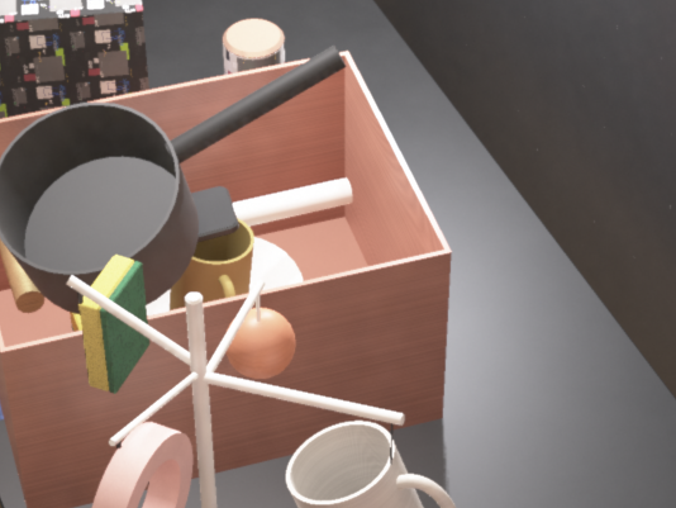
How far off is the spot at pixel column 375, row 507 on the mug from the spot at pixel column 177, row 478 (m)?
0.15
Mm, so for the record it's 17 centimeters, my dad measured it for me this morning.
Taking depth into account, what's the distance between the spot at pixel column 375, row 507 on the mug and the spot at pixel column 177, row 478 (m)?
0.17
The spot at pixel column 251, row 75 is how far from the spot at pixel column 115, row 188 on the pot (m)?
0.22
